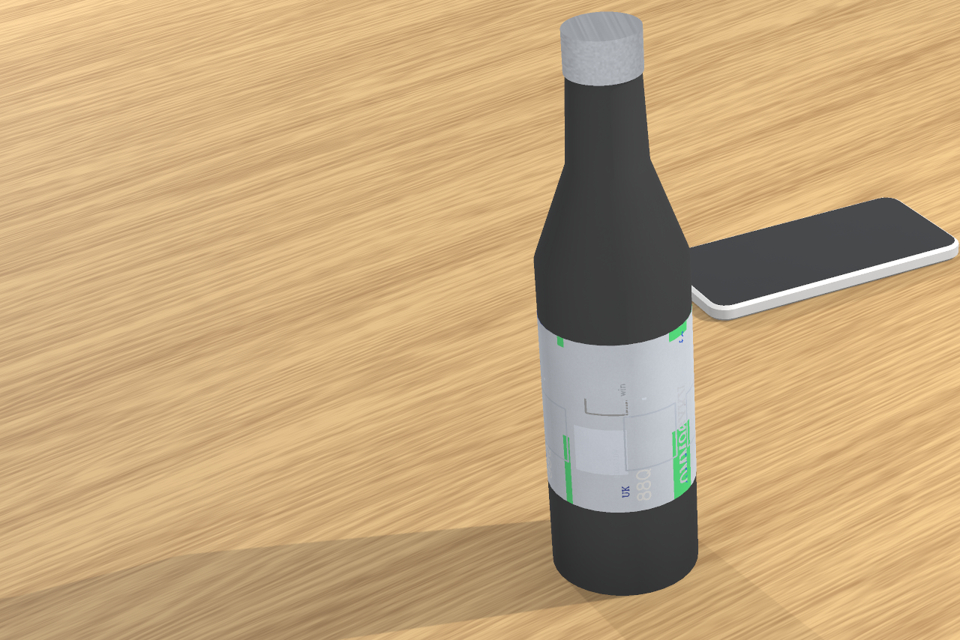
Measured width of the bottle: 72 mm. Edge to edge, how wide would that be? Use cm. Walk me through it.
Actual span ≈ 7.2 cm (from the question)
Answer: 7.2 cm
